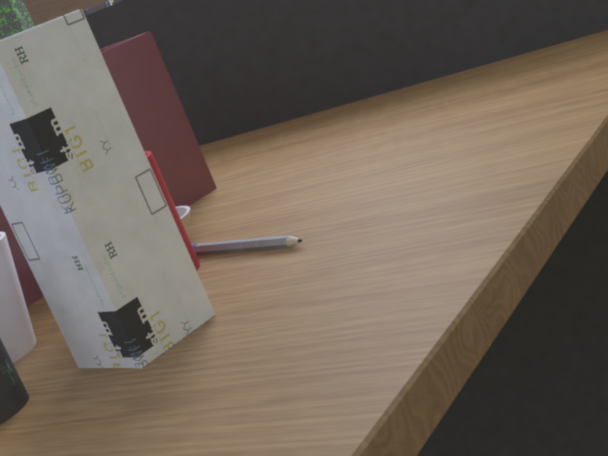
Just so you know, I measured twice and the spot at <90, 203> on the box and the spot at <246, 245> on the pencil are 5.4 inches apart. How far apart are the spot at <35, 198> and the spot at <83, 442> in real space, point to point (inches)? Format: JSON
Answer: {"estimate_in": 4.3}
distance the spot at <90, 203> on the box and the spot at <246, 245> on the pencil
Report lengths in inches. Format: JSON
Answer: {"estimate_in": 5.4}
